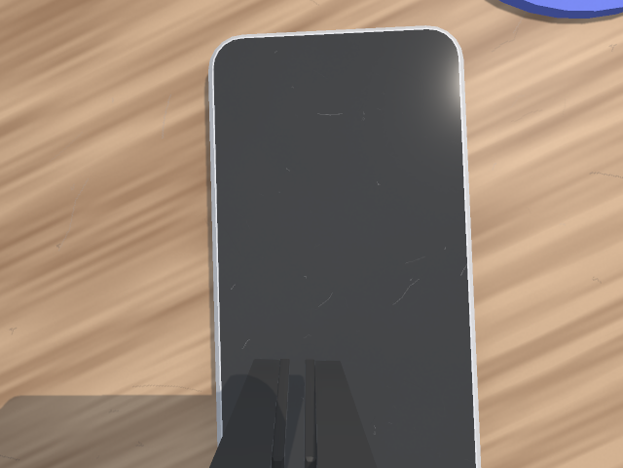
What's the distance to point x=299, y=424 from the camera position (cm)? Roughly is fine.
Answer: Maybe 11cm.
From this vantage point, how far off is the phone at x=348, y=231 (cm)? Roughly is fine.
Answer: That's 12cm.
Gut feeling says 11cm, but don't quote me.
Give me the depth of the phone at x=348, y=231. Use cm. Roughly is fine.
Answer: 12cm or so.
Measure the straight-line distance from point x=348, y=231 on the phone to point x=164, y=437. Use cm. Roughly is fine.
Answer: roughly 8cm
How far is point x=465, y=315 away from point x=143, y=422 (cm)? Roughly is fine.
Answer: Estimated: 10cm.
